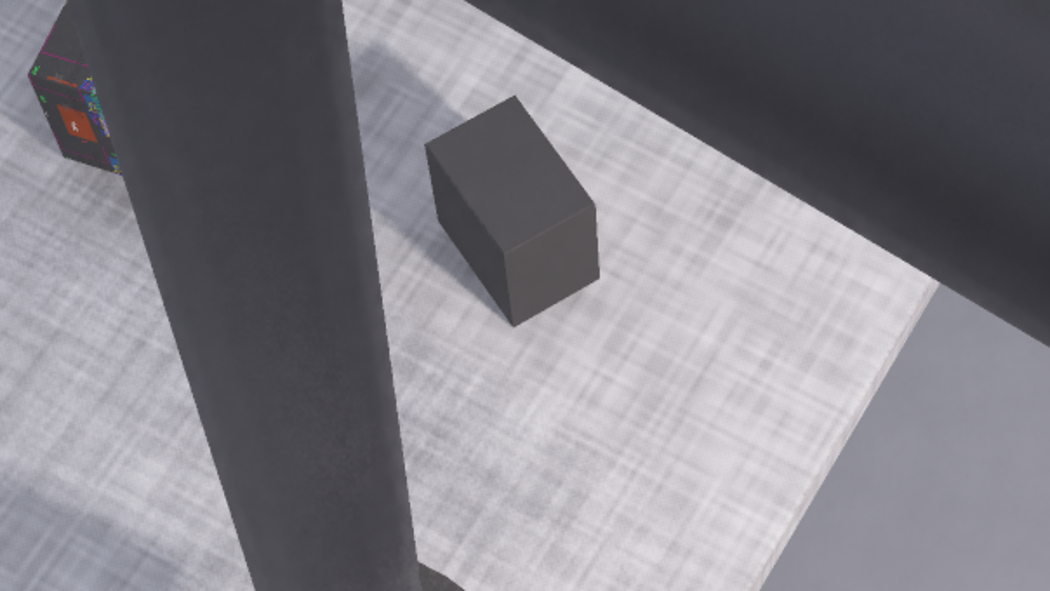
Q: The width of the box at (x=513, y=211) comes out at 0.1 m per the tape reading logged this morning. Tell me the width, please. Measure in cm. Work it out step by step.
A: Real size = 10.0 cm (from the question)
There's nothing to calculate: the width is 10.0 cm.
